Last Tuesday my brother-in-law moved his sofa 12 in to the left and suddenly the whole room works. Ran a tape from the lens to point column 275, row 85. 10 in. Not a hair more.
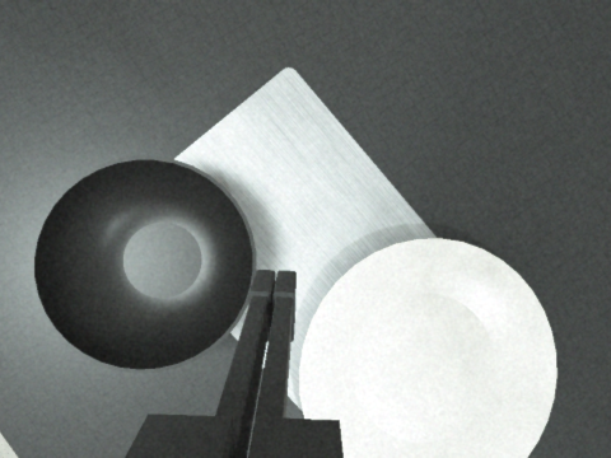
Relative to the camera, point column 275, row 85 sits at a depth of 10 in.
